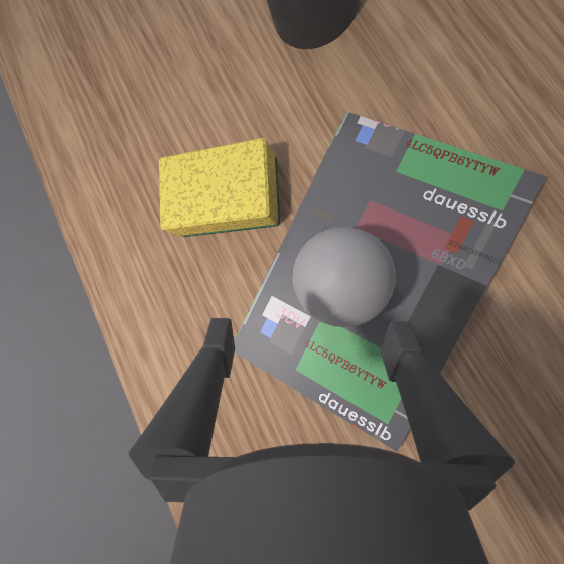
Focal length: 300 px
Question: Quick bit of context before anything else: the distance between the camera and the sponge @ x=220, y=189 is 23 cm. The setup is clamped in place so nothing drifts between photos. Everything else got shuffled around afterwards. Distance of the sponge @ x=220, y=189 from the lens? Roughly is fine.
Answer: 23 cm.

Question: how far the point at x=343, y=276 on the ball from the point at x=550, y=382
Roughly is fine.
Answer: 16 cm.

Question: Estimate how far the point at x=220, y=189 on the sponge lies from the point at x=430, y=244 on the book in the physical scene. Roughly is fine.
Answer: 16 cm.

